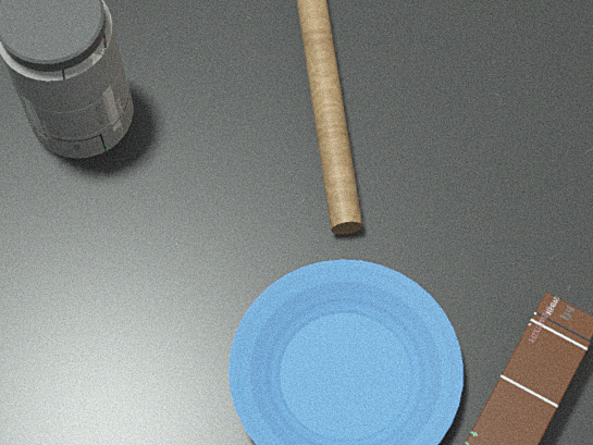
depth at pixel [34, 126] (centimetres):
102
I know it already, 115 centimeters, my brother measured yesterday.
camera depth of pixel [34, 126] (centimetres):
115
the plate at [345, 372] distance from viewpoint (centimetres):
110
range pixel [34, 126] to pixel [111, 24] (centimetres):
14
